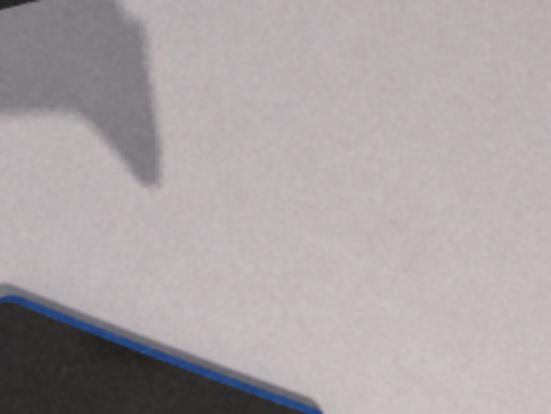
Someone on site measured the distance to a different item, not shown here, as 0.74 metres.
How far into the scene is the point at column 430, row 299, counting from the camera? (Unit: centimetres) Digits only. 25
